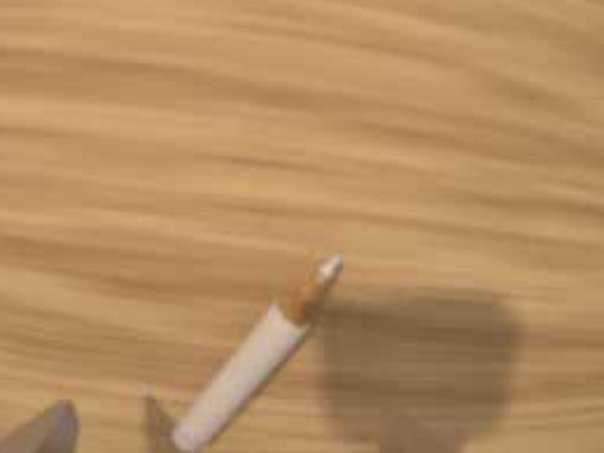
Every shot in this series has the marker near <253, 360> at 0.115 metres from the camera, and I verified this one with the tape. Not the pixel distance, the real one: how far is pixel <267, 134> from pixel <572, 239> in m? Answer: 0.081 m
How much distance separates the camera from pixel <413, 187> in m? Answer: 0.107 m
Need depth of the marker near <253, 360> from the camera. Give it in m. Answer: 0.115 m
